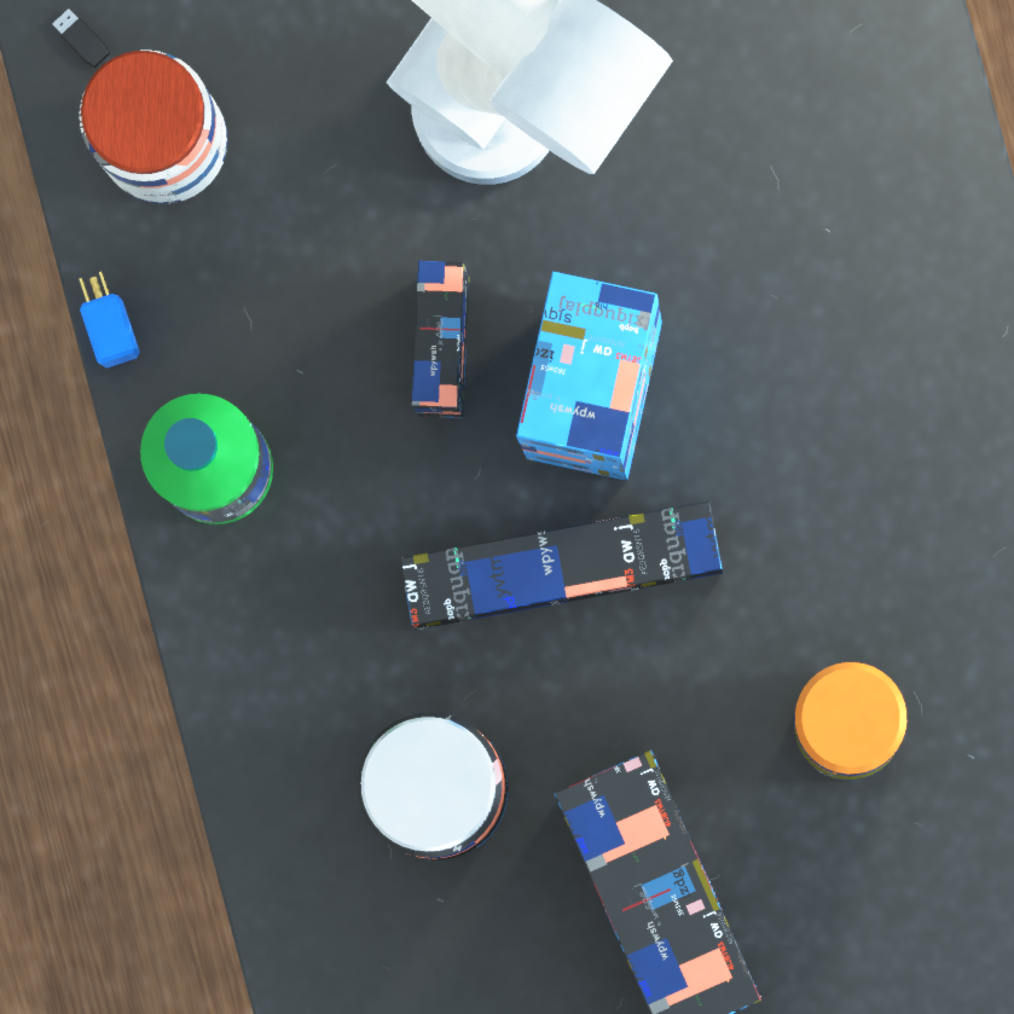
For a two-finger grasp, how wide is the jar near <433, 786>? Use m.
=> about 0.09 metres
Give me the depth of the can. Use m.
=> about 3.42 metres
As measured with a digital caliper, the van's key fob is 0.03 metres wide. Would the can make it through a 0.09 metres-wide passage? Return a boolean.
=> true
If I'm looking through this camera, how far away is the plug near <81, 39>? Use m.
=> about 3.56 metres
